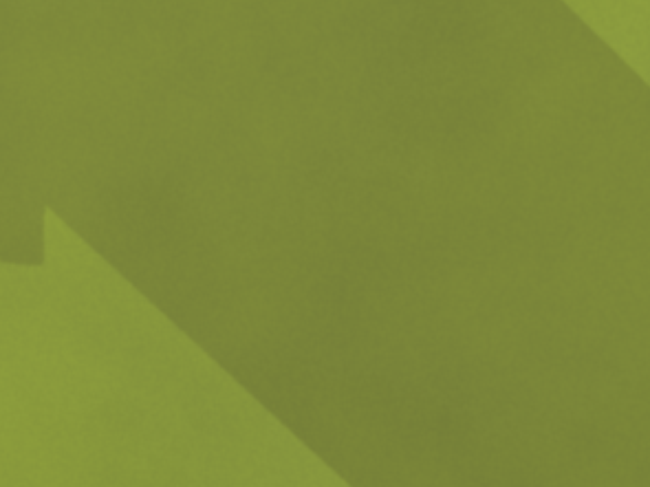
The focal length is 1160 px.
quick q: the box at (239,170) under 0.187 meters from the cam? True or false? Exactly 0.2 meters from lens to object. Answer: False
